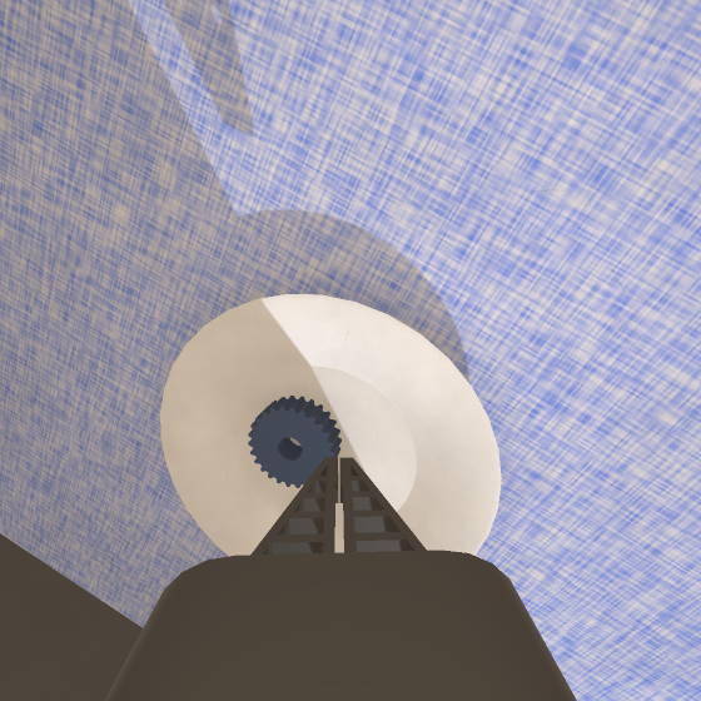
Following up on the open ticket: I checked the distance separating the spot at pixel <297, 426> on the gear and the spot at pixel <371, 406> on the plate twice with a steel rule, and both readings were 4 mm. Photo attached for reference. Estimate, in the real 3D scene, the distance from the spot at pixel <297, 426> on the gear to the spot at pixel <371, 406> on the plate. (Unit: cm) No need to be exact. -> That 4 mm doesn't fit this picture. I'd estimate 4 cm.
